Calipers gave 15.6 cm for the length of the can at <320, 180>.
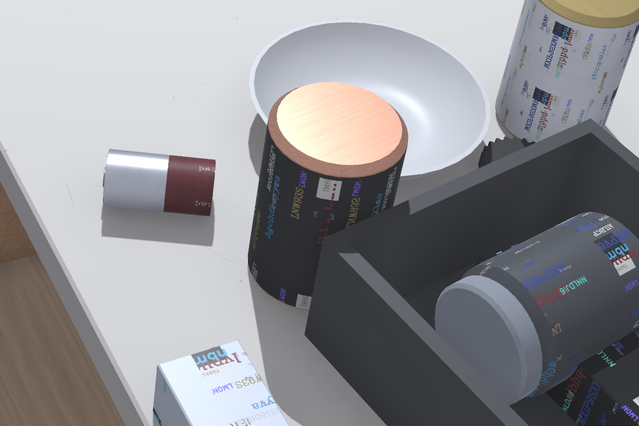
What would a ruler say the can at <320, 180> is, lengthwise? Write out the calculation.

Real span = 15.6 cm (from the question)
No estimate is needed, so the answer is 15.6 cm.
